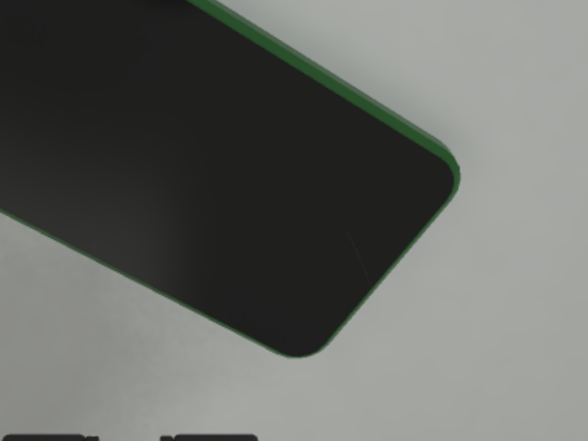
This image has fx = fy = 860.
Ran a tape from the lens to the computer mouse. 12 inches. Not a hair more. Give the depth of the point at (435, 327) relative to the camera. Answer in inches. ~9.2 inches.
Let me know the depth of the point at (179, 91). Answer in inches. ~7.3 inches.
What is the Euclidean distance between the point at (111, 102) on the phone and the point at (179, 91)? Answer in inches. ~0.6 inches.
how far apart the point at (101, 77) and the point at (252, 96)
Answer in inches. ~1.3 inches.
